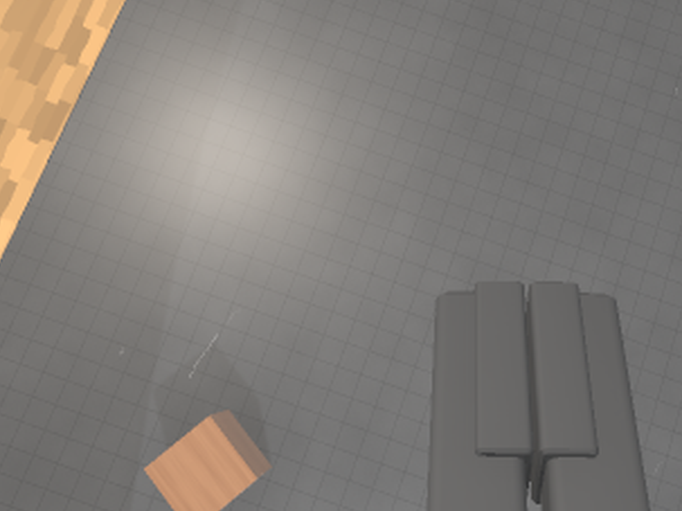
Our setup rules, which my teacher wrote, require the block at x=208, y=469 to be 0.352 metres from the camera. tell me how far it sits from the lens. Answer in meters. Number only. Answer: 0.391
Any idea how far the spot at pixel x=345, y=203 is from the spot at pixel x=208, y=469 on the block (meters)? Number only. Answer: 0.152
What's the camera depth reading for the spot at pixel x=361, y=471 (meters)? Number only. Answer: 0.42
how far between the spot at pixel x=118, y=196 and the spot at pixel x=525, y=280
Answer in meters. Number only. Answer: 0.232
